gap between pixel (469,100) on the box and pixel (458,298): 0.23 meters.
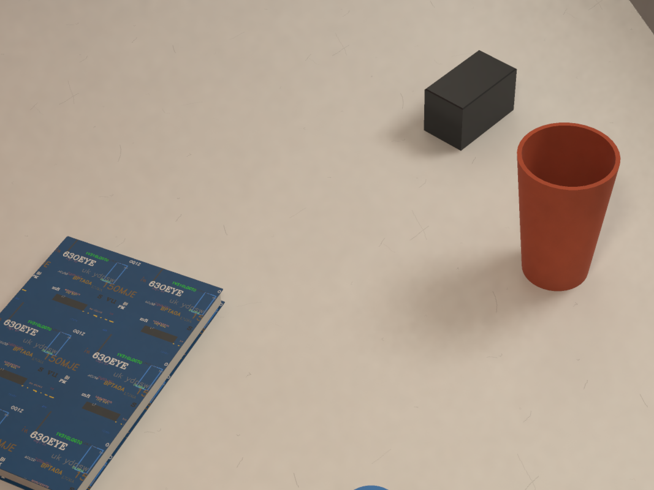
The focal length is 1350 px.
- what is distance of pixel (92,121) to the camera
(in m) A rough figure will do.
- About 1.45 meters.
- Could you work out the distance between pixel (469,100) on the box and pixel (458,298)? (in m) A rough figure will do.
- 0.23 meters.
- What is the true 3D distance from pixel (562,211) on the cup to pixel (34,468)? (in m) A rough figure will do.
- About 0.5 meters.
